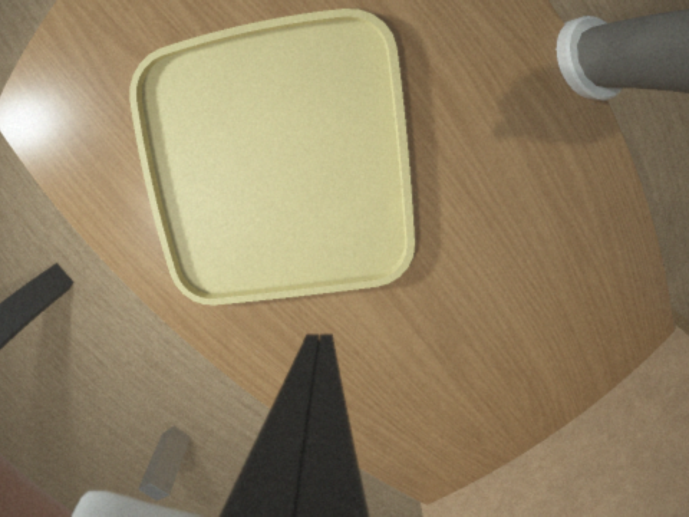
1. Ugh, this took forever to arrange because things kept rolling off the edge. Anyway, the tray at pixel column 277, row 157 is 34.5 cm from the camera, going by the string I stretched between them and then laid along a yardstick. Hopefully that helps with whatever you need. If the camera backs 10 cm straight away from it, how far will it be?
That would be 44.5 cm.
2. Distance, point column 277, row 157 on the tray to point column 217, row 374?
Going straight from point column 277, row 157 on the tray to point column 217, row 374 covers 169.2 cm.
